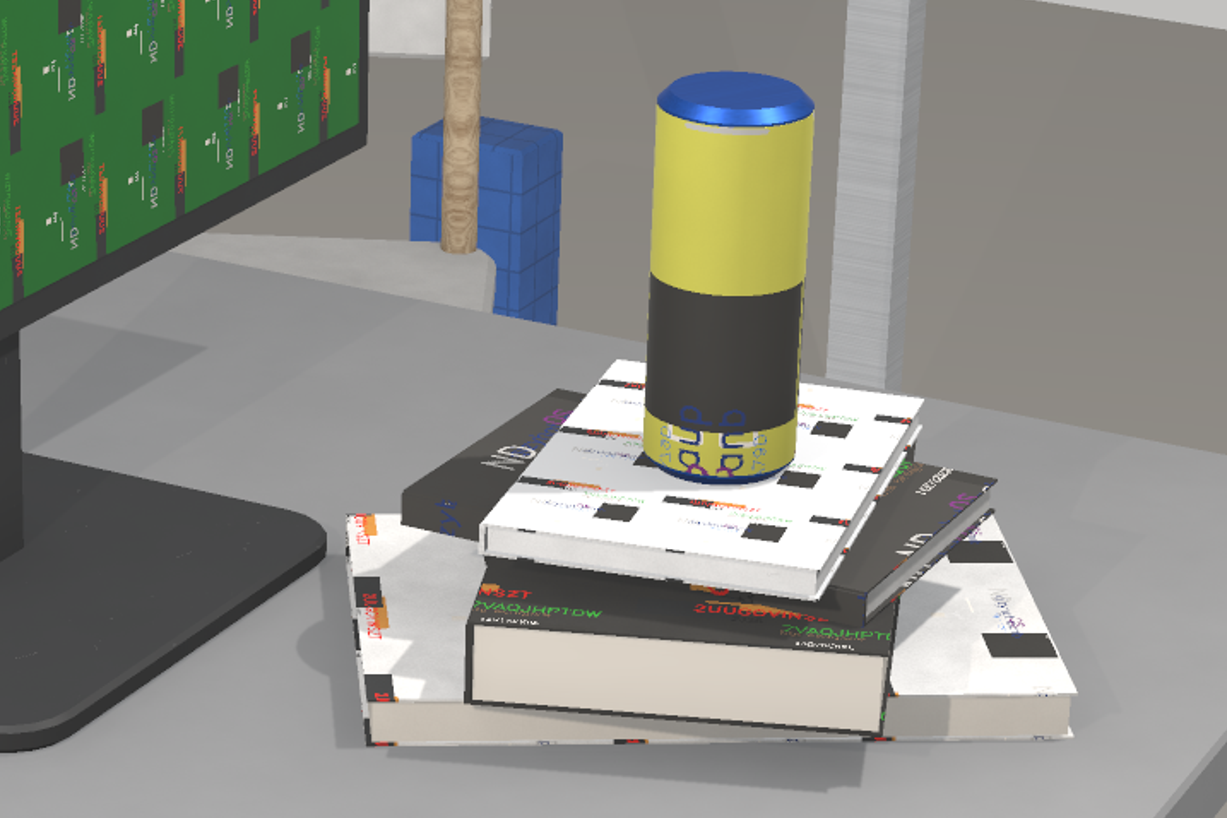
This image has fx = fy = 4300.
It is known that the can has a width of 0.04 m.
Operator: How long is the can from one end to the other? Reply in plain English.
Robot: It's 0.11 m long.
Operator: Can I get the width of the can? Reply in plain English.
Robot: The stated value is 0.04 m.
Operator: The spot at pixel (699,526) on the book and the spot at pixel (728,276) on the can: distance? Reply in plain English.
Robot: I get 0.07 m.
